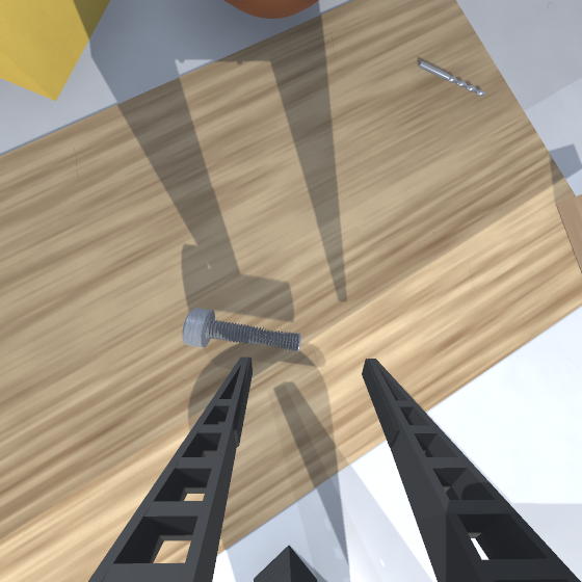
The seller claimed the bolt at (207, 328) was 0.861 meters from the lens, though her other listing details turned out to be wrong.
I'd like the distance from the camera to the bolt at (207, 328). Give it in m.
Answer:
The camera depth at the bolt at (207, 328) is 0.122 meters.
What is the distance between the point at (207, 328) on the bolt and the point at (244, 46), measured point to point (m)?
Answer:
From the point at (207, 328) on the bolt to the point at (244, 46) it is 0.208 meters.
